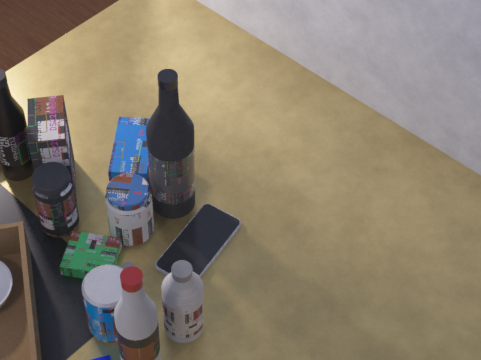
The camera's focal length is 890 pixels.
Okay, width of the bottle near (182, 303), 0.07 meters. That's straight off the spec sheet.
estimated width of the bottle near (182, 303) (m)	0.07
